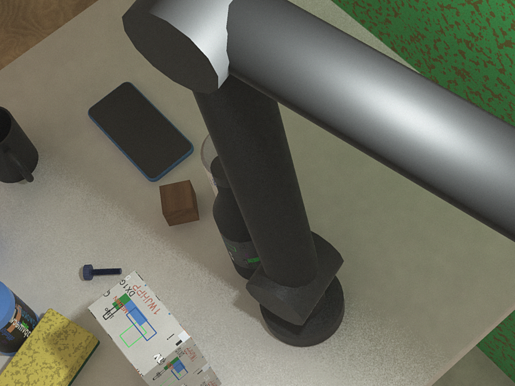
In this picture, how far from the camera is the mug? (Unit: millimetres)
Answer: Close to 1106 mm.
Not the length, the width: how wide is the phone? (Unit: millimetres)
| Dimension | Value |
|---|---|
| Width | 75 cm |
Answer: It looks closer to 75 mm, so I'd double-check that 75 cm.
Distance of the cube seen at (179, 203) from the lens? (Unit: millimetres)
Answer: Looks like 1060 mm.
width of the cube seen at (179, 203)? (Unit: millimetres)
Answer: 43 mm, roughly.
